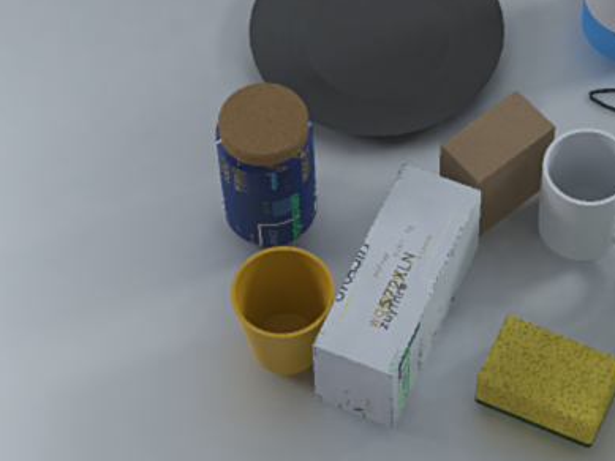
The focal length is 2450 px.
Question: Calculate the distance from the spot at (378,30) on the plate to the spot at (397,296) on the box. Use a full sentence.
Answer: A straight line from the spot at (378,30) on the plate to the spot at (397,296) on the box would be 0.31 meters long.

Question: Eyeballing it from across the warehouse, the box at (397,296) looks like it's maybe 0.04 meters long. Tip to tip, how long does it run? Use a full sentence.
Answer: The span of the box at (397,296) along its longest direction is 0.19 meters.

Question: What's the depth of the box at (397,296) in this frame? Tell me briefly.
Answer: The box at (397,296) sits 1.83 meters from the camera.

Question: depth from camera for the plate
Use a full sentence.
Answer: Relative to the camera, the plate sits at a depth of 2.06 meters.

